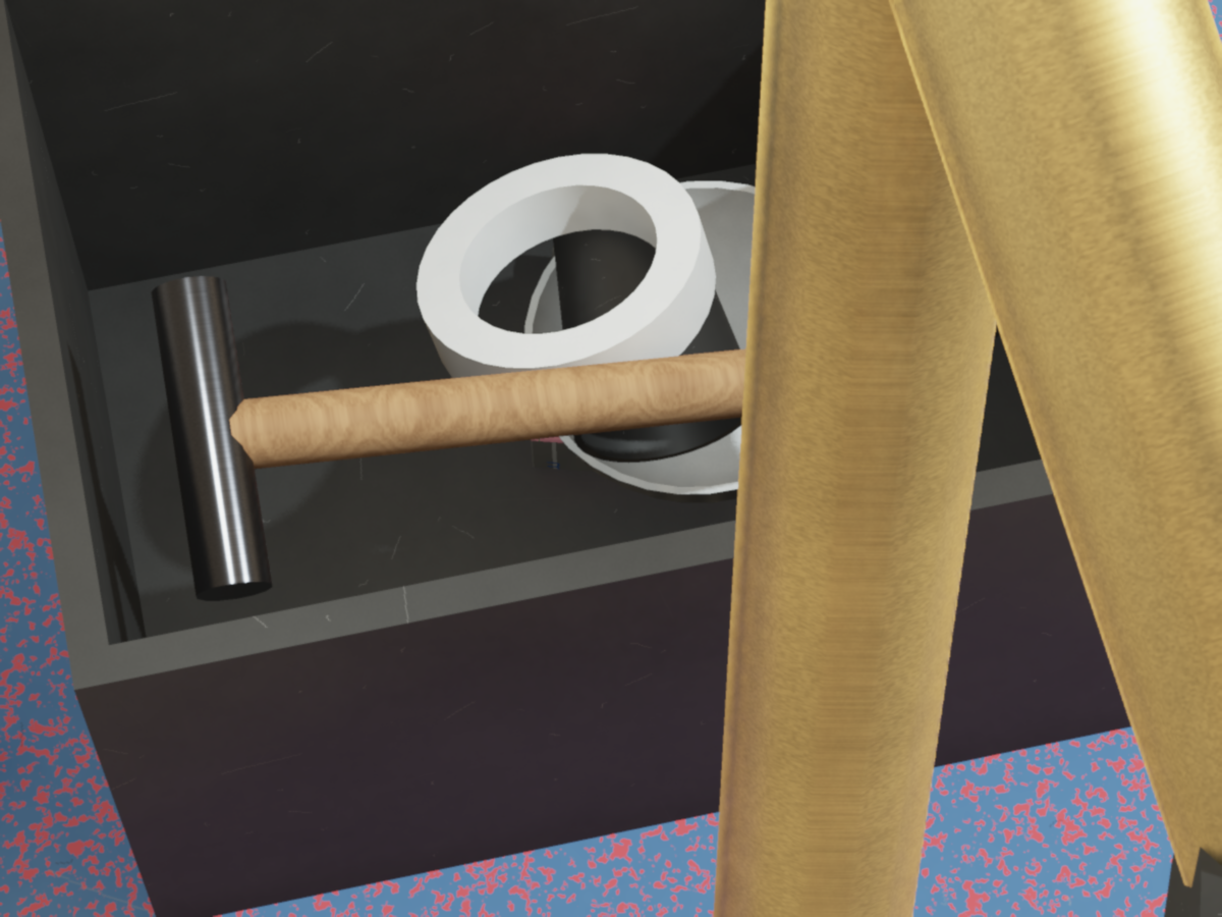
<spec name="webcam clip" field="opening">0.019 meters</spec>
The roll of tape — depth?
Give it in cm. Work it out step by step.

True span ≈ 11.1 cm
Edge pixels: (418, 276), (708, 247)
Apparent span = √((708 − 418)² + (276 − 247)²) = 291 px
Focal length ≈ 3510 px
Distance = focal length × true span ÷ apparent span = 3510 × 11.1 ÷ 291 = 133.9 cm
